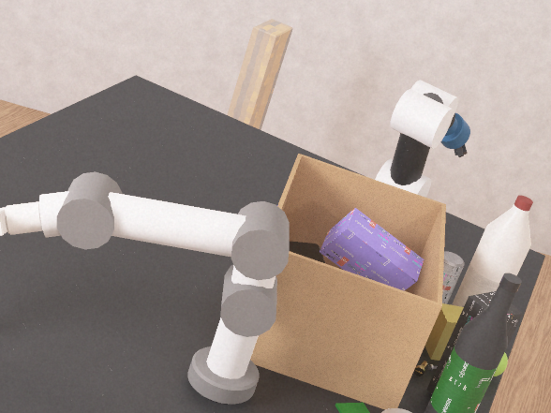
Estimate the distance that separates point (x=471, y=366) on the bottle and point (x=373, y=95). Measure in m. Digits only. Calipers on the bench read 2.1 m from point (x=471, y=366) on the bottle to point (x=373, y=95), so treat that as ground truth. 2.1
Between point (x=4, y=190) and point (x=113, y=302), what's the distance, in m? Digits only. 0.28
